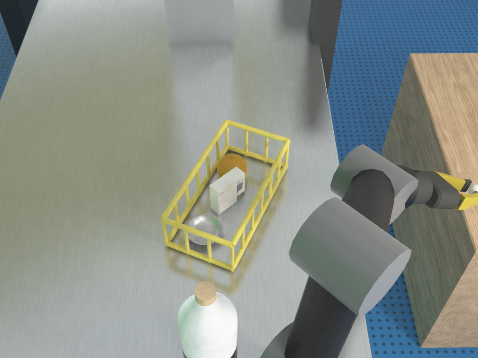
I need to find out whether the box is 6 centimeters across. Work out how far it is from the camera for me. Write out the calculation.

True span ≈ 9.2 cm
Endpoints: (210, 202), (245, 177)
Apparent span = √((245 − 210)² + (202 − 177)²) = 43 px
Focal length ≈ 570 px
Distance = focal length × true span ÷ apparent span = 570 × 9.2 ÷ 43 = 122.0 cm
